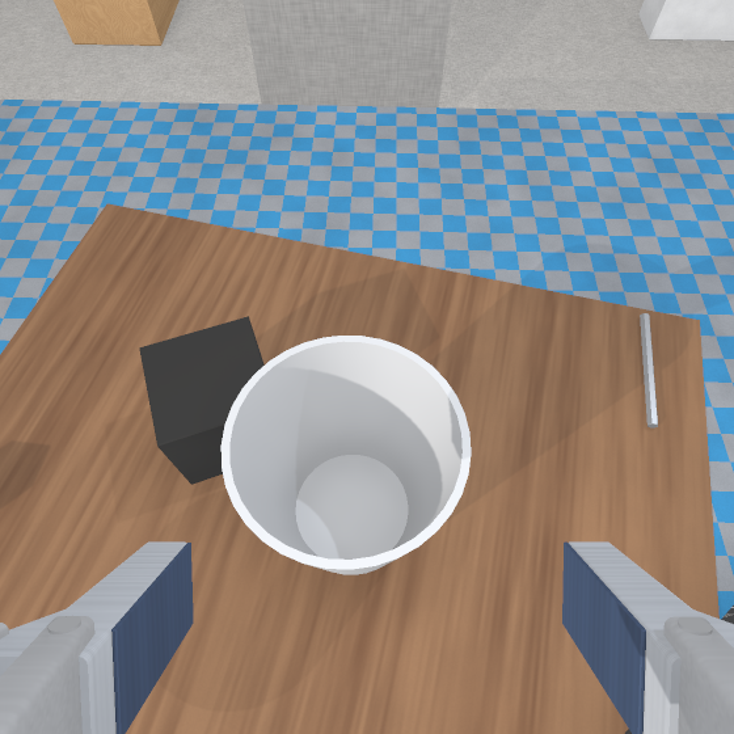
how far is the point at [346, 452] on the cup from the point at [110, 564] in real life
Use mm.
122 mm
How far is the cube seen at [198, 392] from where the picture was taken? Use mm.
240 mm
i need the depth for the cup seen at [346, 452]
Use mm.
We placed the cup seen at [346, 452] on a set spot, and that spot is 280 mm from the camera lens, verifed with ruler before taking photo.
280 mm
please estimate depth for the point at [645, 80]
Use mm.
1693 mm
